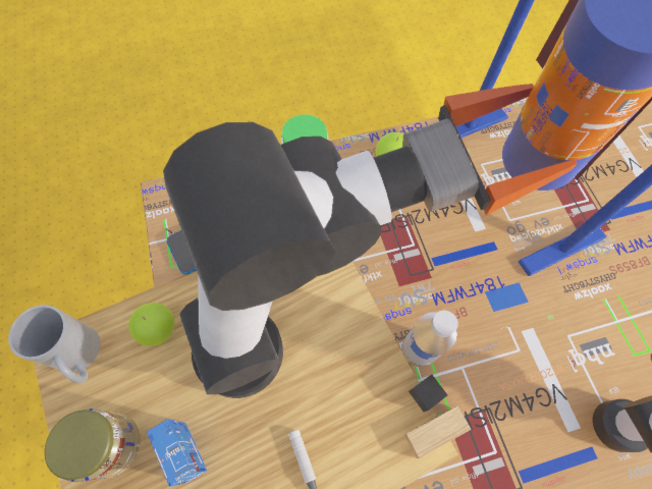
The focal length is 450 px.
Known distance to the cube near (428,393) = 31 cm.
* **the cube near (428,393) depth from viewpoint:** 31 cm.
